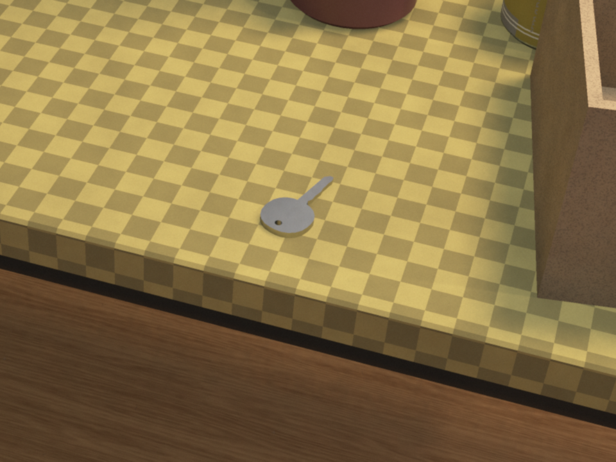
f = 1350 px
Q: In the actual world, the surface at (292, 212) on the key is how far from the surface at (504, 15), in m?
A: 0.241
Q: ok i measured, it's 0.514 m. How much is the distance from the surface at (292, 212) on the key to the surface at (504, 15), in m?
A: 0.514
